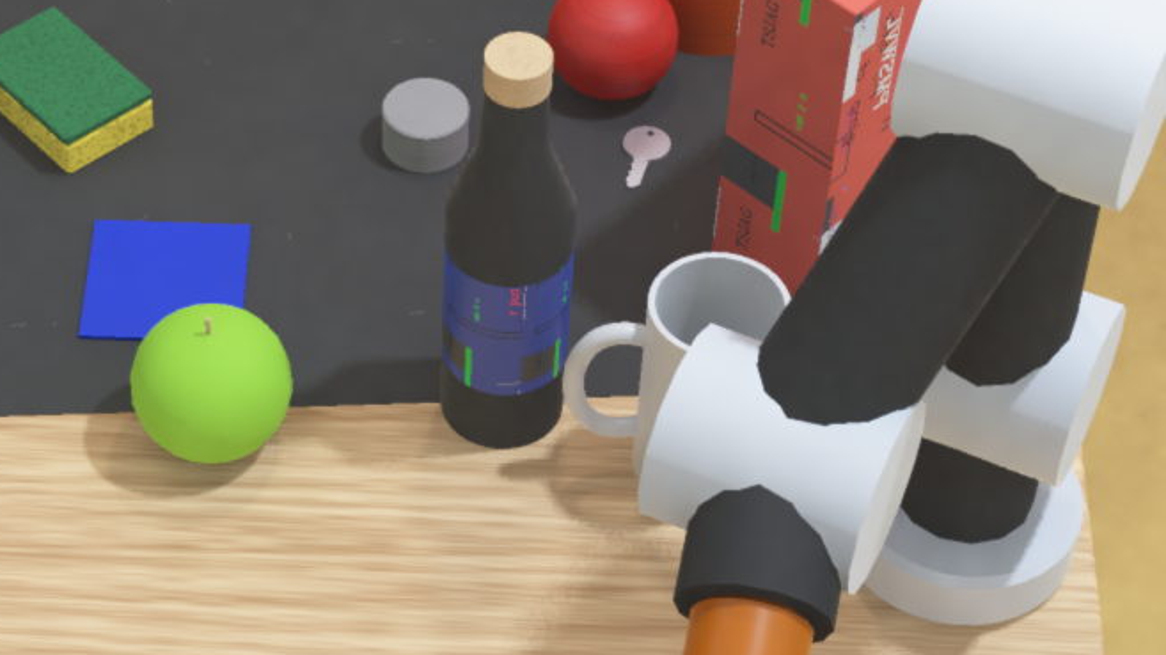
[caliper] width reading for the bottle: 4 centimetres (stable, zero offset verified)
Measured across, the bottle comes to 4 centimetres.
